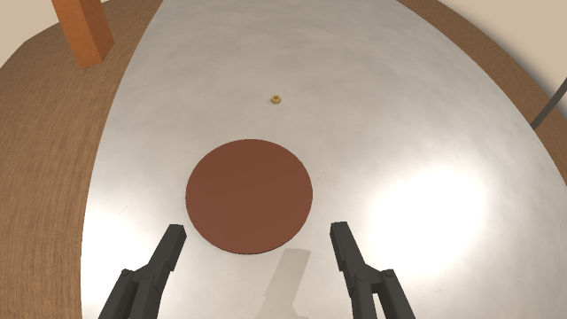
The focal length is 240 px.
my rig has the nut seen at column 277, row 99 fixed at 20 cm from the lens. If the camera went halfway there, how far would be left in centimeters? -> 10
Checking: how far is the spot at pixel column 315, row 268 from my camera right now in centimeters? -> 12.7
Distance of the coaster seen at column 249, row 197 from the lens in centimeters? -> 14.8
